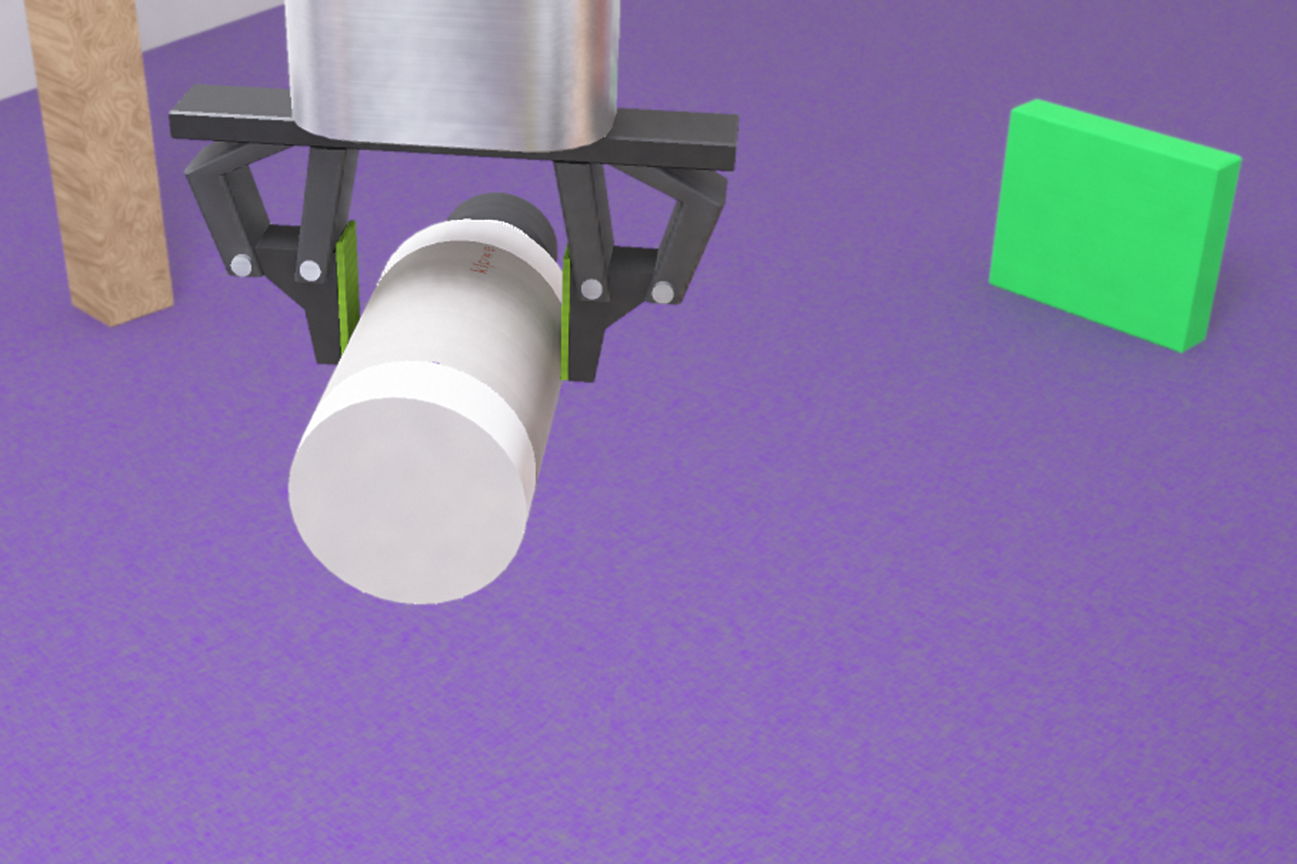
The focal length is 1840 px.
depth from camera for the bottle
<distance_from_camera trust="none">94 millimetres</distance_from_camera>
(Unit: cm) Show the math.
Real size ≈ 4.5 cm
Edge pixels: (346, 349), (546, 444)
Size in the image = sqrt((546 - 346)^2 + (444 - 349)^2) = 221 px
Distance from the camera = focal length * real size / size in the image = 1840 * 4.5 / 221 = 37.5 cm
